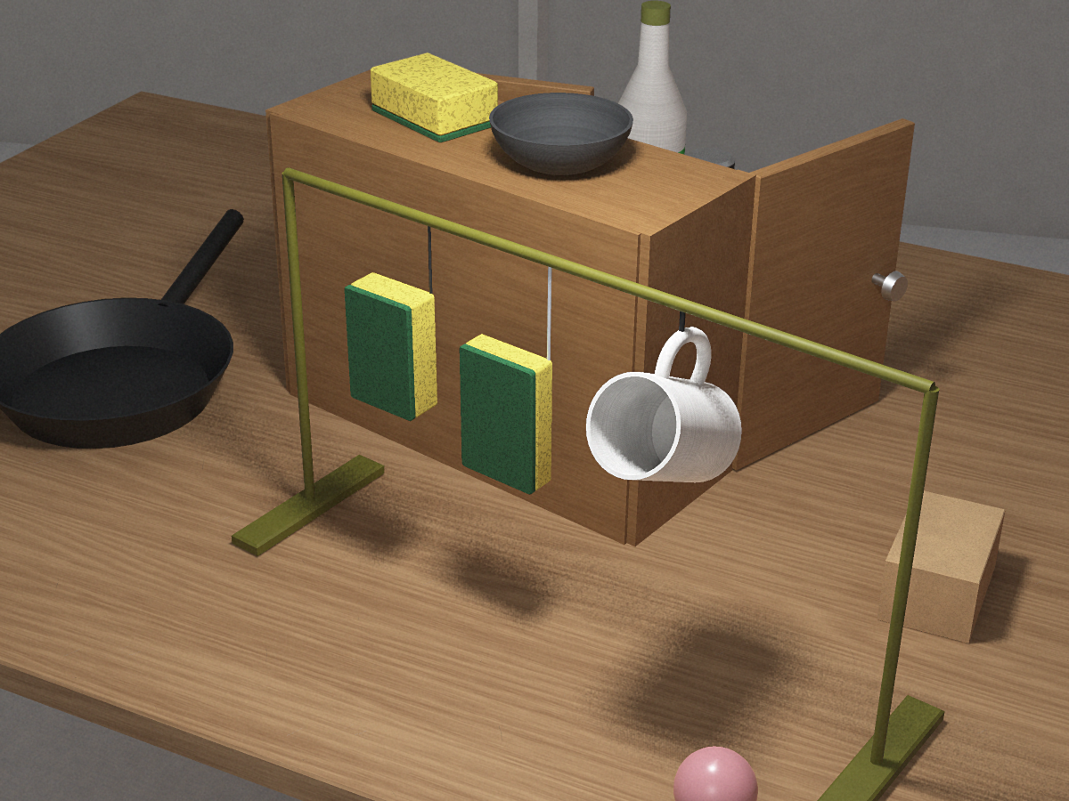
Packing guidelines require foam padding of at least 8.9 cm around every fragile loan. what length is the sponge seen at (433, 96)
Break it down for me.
Depth ~ 146.9 cm
Edge pixels: (371, 71), (489, 121)
Size in the image = sqrt((489 - 371)**2 + (121 - 71)**2) = 128 px
Focal length ~ 1690 px
Real size = depth * size in the image / focal length = 146.9 * 128 / 1690 = 11.1 cm
